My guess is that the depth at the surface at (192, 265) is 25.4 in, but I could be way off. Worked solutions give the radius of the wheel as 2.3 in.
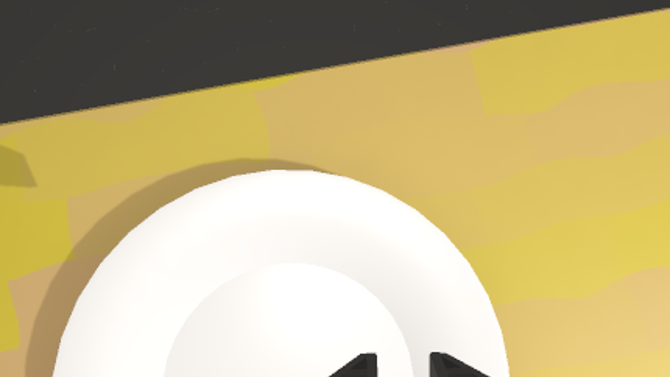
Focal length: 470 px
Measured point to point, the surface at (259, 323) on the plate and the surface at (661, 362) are 8.8 in apart.
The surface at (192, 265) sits 9.5 in from the camera.
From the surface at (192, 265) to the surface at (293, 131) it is 3.5 in.
